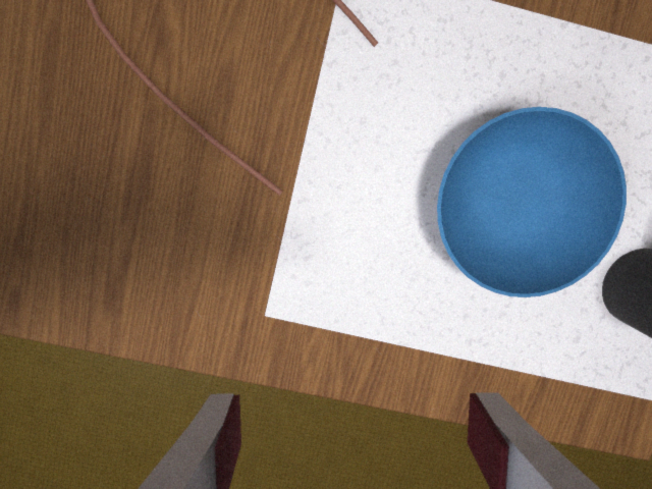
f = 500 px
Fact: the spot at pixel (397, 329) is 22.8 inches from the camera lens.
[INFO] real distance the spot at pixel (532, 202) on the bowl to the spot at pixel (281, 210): 11 inches
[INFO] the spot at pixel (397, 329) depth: 22.8 inches
